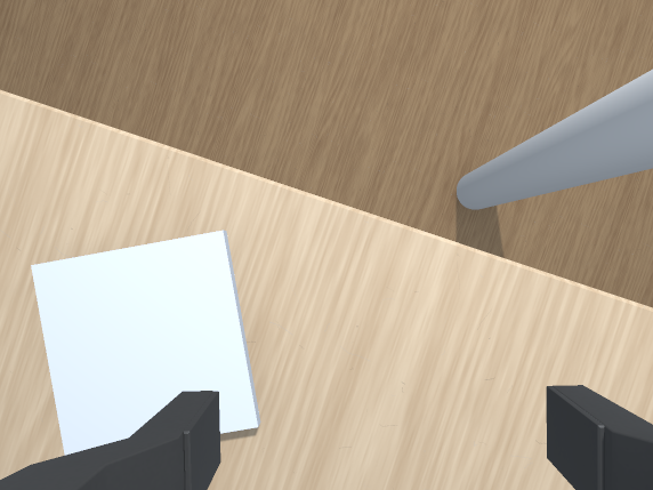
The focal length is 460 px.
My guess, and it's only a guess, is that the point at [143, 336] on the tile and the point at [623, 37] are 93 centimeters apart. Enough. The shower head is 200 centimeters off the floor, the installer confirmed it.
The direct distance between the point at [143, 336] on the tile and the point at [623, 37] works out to 127.5 centimeters.
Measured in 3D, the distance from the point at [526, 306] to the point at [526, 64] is 104.1 centimeters.
